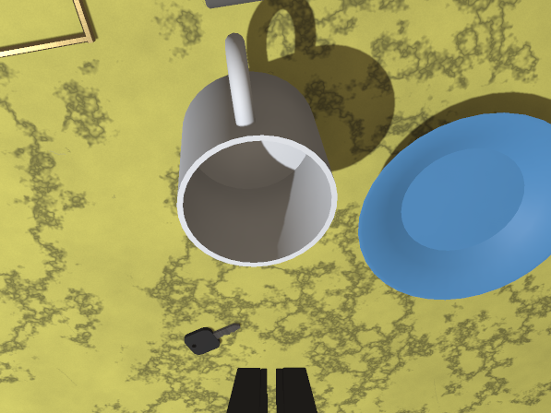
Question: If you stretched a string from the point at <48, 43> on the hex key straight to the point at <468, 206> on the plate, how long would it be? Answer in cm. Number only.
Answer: 29

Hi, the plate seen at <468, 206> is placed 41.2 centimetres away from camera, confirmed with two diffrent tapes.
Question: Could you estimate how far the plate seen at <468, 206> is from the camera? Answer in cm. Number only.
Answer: 41.2

